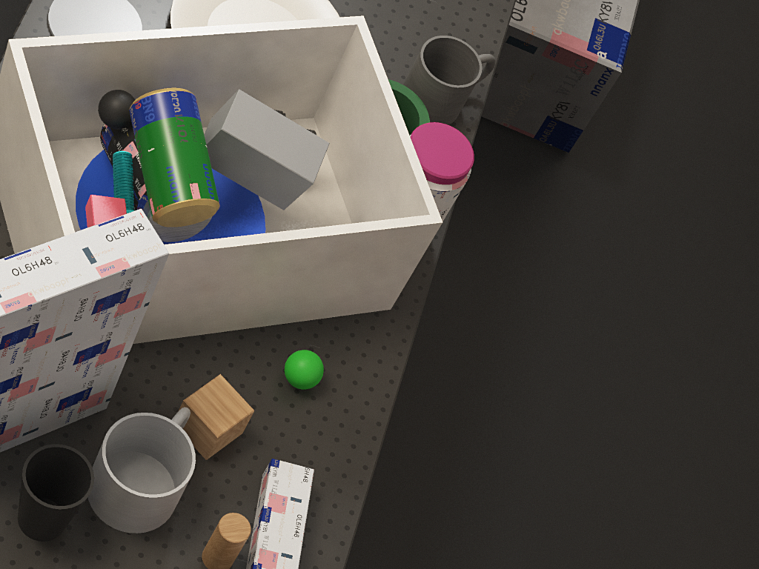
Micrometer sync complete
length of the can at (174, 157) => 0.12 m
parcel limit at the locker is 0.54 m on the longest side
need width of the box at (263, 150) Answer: 0.08 m
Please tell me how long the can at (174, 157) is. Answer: 0.12 m
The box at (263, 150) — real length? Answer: 0.11 m
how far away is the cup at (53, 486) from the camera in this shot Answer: 1.7 m
